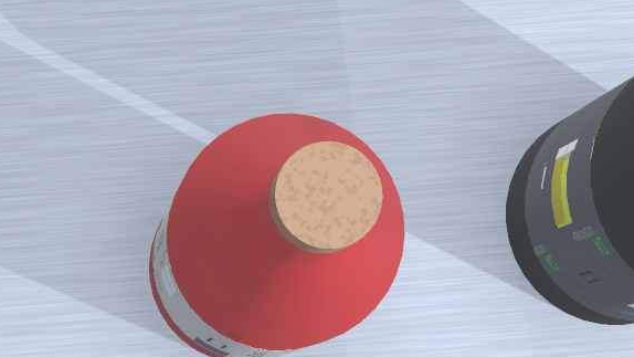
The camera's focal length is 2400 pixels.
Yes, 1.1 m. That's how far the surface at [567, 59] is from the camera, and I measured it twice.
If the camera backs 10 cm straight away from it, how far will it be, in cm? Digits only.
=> 120
